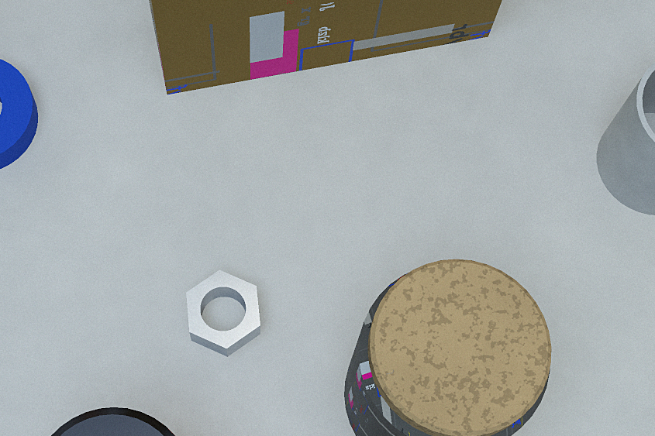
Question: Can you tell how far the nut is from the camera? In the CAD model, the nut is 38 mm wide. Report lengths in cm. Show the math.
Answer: Actual span: about 3.8 cm (your figure)
Opposite edges: (188, 316), (258, 310)
Apparent span = sqrt((258 - 188)^2 + (316 - 310)^2) = 70 px
Focal length: about 1210 px
Depth = focal length * actual span / apparent span = 1210 * 3.8 / 70 = 65.7 cm
